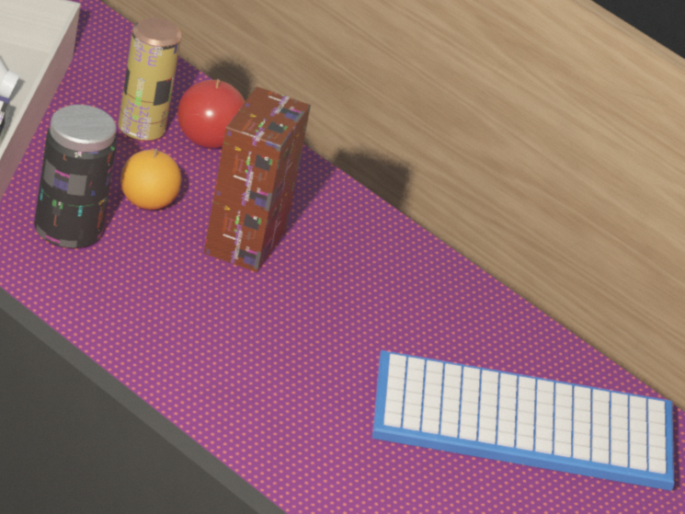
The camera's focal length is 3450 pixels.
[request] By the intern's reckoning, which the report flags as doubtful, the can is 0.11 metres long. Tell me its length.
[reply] 0.14 metres
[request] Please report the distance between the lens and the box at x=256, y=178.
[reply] 3.56 metres
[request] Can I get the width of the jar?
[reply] 0.07 metres
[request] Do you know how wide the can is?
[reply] 0.05 metres
